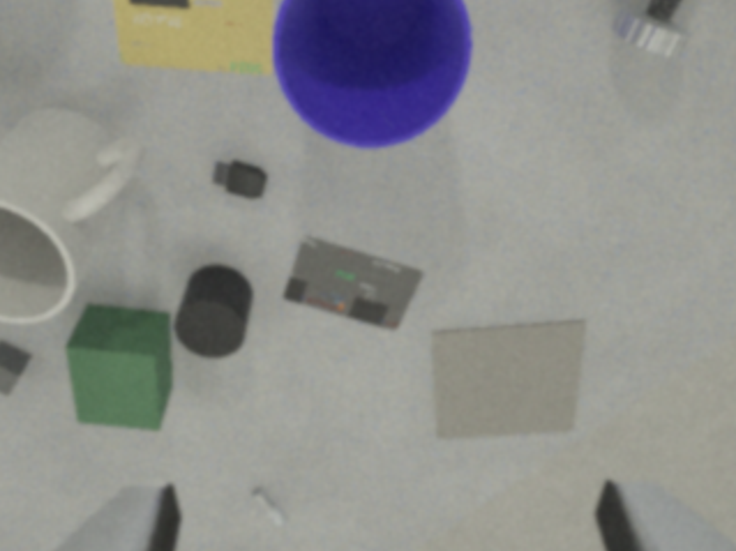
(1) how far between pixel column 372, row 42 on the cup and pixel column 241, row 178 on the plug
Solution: 111 mm
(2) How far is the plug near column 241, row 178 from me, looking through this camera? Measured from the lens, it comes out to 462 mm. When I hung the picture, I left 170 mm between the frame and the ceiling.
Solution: 462 mm
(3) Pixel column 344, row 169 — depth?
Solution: 470 mm
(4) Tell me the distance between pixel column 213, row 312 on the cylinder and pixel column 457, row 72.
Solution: 223 mm
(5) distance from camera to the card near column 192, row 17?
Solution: 421 mm
